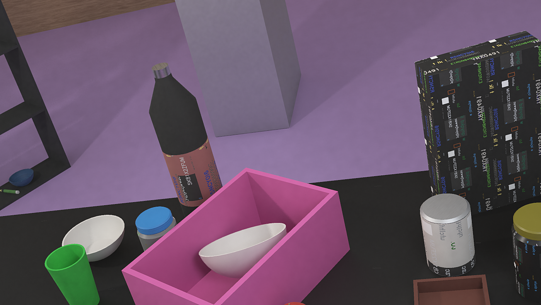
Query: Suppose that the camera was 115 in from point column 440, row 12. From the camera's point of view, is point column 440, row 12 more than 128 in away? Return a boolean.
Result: False
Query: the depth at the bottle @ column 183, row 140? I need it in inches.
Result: 42 in.
